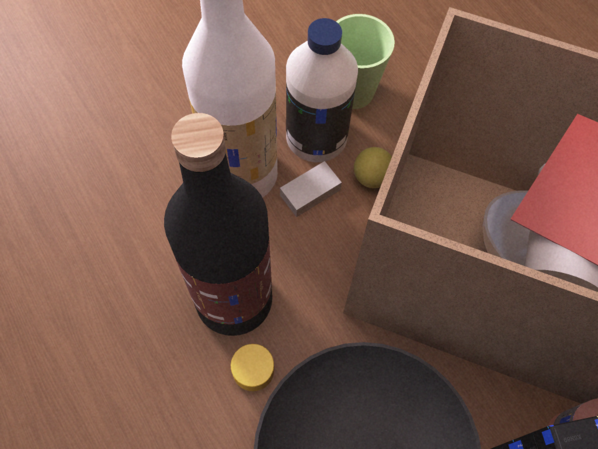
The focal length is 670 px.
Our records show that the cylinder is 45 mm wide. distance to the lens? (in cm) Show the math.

Physical span ≈ 4.5 cm (from the question)
Opposite edges: (230, 367), (273, 367)
Apparent span = 273 - 230 = 43 px
Distance = focal length × physical span / apparent span = 670 × 4.5 / 43 = 70.1 cm
